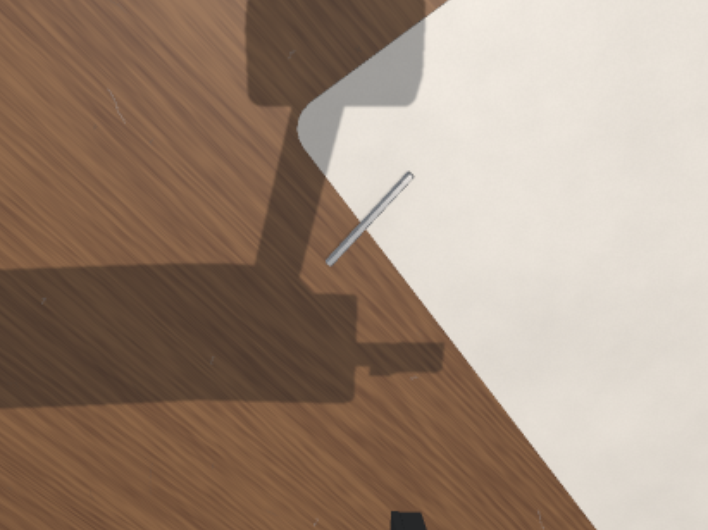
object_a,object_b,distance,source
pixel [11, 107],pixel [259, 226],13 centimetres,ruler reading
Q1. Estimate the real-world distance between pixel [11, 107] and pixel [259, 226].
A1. 13 centimetres

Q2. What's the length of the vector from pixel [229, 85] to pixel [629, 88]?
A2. 18 centimetres

